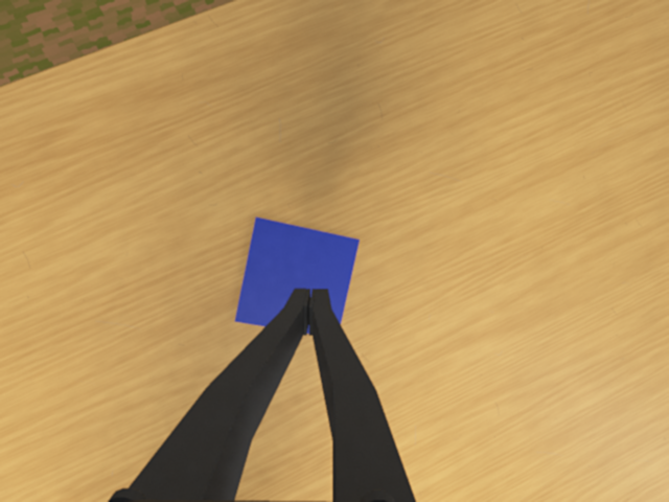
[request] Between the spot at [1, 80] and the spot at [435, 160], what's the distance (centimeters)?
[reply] I'd say 108 centimeters.
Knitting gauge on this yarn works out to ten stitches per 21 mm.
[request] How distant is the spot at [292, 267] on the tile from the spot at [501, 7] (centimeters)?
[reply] I'd say 30.2 centimeters.
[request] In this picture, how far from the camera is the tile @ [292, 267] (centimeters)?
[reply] Somewhere near 26.8 centimeters.
